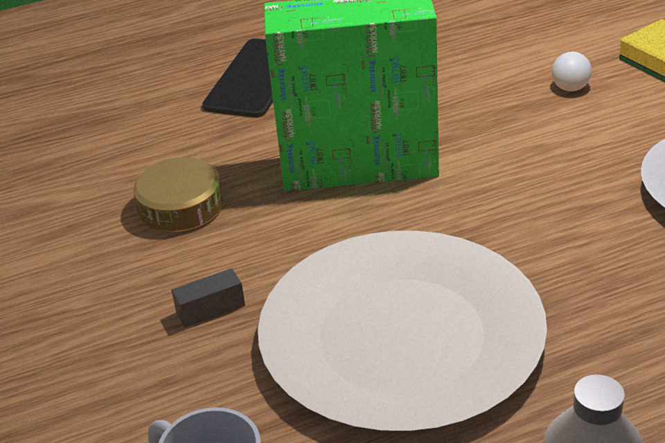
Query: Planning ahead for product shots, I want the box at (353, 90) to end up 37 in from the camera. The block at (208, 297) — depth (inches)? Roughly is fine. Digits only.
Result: 39
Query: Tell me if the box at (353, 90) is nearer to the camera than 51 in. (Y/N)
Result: Y
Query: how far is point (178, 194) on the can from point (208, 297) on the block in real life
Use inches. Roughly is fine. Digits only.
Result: 6
